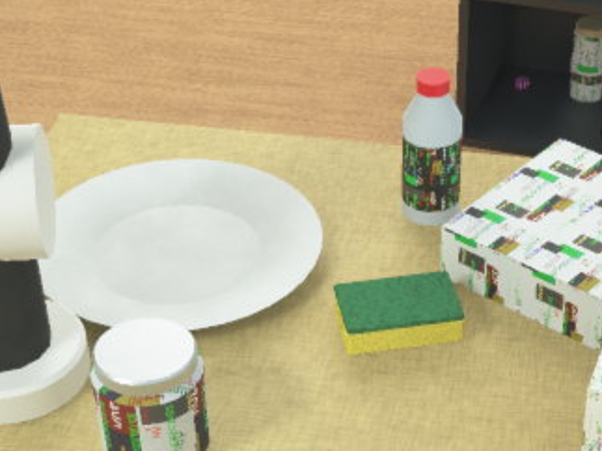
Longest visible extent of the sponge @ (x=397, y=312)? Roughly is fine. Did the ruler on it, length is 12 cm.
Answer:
12 cm
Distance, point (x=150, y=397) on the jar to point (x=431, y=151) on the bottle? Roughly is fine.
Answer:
46 cm
